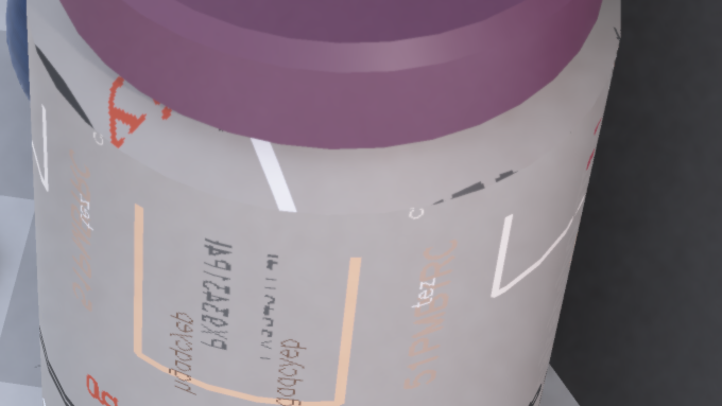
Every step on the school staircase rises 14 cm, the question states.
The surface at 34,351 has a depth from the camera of 35 cm.
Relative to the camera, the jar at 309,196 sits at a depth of 25 cm.
